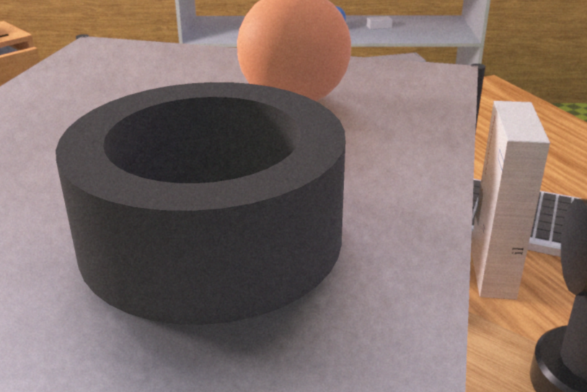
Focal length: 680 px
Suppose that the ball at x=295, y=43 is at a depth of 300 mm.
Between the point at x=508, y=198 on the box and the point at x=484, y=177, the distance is 66 mm.
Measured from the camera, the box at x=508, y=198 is 561 mm away.
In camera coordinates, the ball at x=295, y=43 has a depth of 300 mm.
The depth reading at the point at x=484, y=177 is 624 mm.
